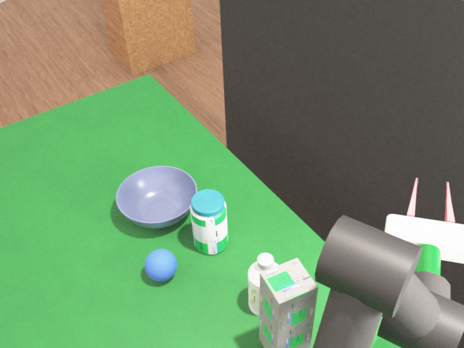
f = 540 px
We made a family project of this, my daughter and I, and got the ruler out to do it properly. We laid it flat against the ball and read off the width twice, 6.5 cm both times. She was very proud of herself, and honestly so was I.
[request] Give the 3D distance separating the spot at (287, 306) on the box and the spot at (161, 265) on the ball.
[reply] 32.8 cm
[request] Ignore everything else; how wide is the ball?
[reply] 6.5 cm, going by the figure you gave.
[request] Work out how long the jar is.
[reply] 14.4 cm.
